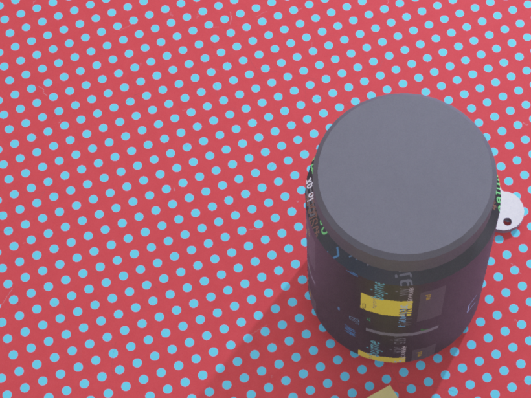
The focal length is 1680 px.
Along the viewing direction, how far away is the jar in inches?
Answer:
The jar sits about 25.1 inches away.
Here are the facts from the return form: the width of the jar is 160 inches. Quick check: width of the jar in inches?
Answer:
I think there's been a mix-up: it looks like 2.9 inches, not 160 inches.
